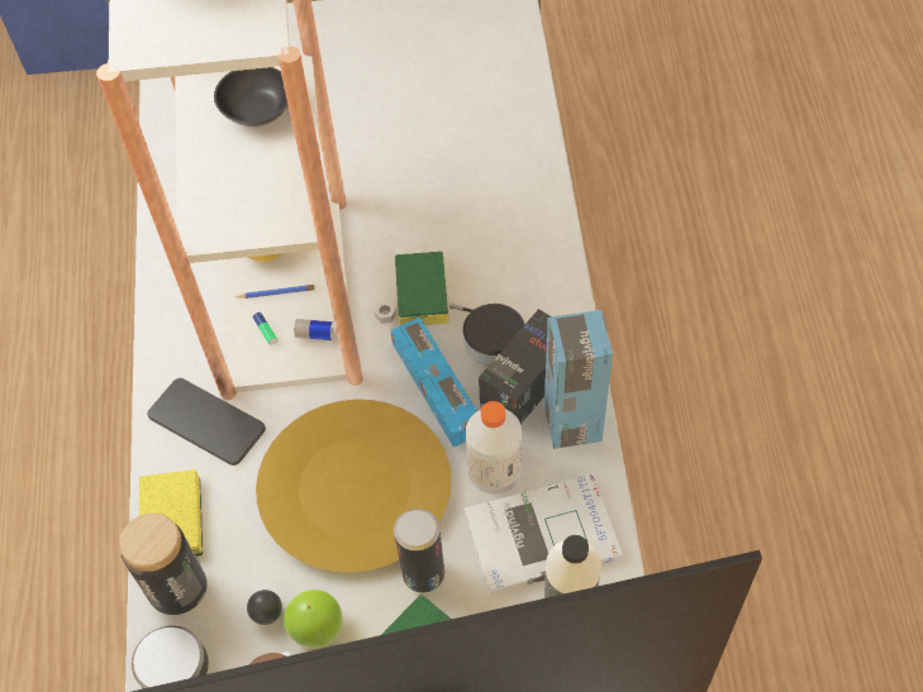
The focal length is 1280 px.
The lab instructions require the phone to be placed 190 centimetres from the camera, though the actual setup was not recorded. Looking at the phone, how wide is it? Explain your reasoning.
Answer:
Distance ≈ 169.4 cm
Opposite edges: (193, 443), (218, 399)
Span in pixels = √((218 − 193)² + (443 − 399)²) = 51 px
Real span = distance × span in pixels ÷ focal length = 169.4 × 51 ÷ 1280 = 6.7 cm
